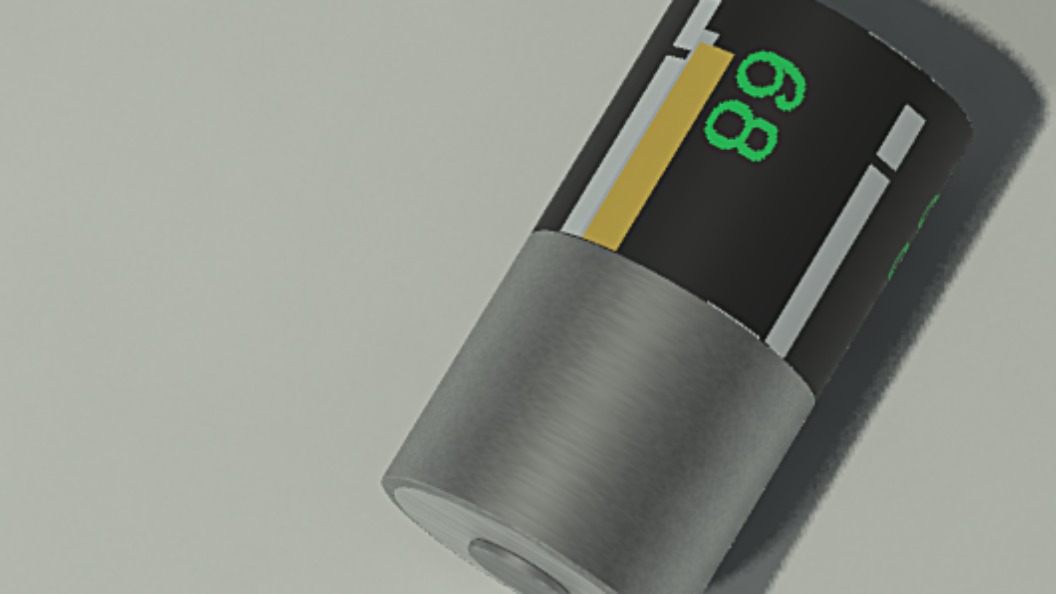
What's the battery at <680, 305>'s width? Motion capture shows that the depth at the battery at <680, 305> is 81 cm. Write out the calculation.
Distance from the camera = 81.0 cm (given)
Opposite edges: (539, 219), (821, 389)
Apparent size = sqrt((821 - 539)^2 + (389 - 219)^2) = 329 px
Focal length ≈ 8070 px
Real size = distance from the camera * apparent size / focal length = 81.0 * 329 / 8070 = 3.3 cm
